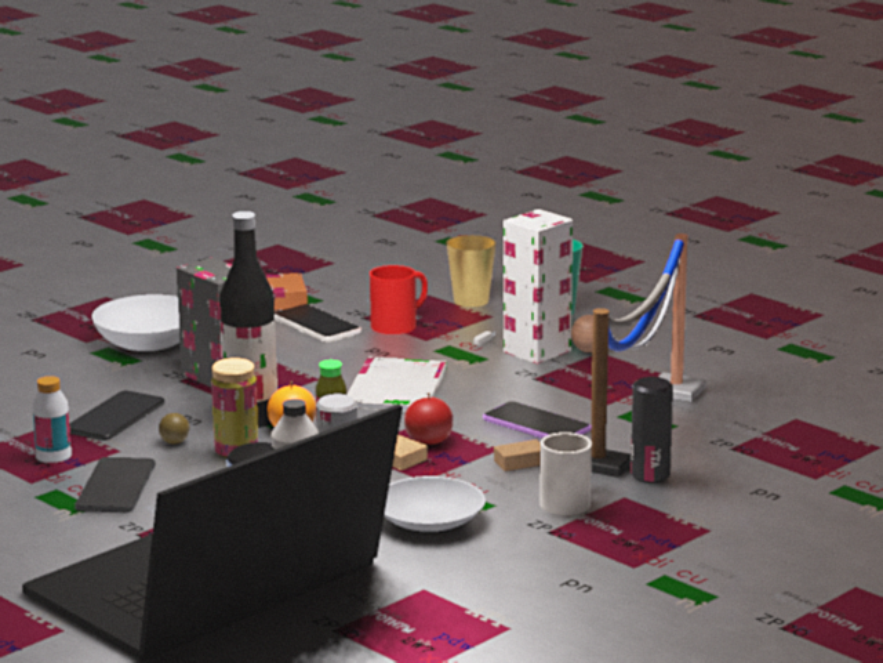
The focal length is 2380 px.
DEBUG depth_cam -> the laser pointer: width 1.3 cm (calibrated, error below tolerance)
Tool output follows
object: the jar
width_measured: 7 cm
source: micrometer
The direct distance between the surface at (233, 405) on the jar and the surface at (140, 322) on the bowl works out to 64 cm.
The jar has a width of 7 cm.
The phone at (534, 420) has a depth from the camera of 393 cm.
